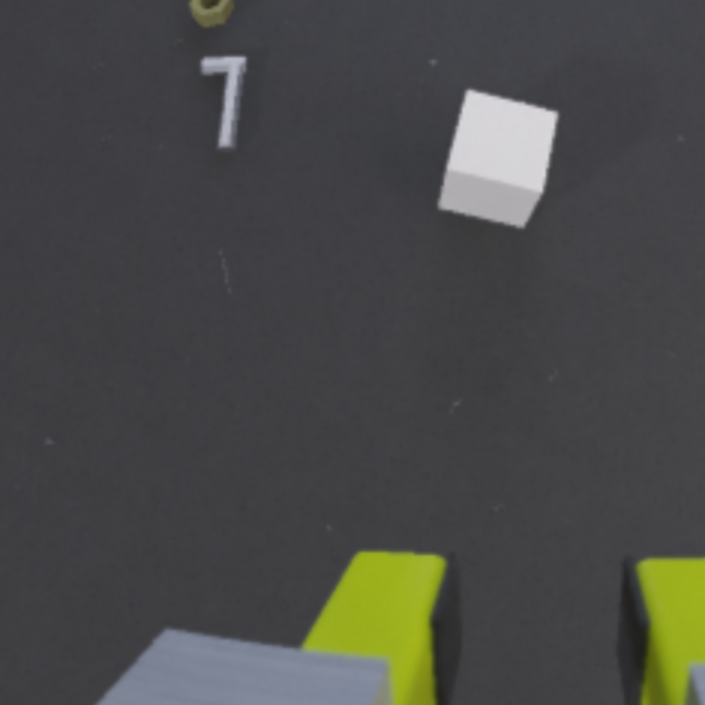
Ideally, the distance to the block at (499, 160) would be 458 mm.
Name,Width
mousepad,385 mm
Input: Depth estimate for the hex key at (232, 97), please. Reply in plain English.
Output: Maybe 255 mm.
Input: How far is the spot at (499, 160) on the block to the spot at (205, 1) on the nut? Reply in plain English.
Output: They're about 155 mm apart.
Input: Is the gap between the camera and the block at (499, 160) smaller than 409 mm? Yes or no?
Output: Yes
